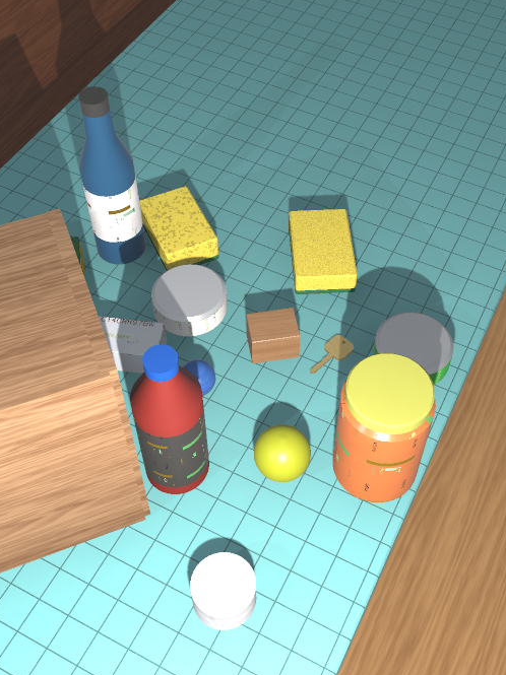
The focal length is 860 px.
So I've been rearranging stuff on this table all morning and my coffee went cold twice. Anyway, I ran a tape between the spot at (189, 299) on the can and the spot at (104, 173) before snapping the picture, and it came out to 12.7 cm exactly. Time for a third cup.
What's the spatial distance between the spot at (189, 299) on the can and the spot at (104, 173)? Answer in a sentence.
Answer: Measured in 3D, the distance from the spot at (189, 299) on the can to the spot at (104, 173) is 12.7 cm.
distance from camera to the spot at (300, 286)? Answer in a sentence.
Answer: The depth at the spot at (300, 286) is 75.8 cm.
